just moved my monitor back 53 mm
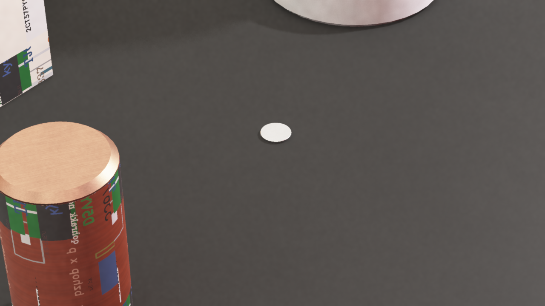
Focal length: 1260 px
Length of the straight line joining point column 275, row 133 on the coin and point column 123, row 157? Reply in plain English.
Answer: Looks like 104 mm.
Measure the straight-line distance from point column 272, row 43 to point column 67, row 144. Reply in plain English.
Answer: roughly 324 mm
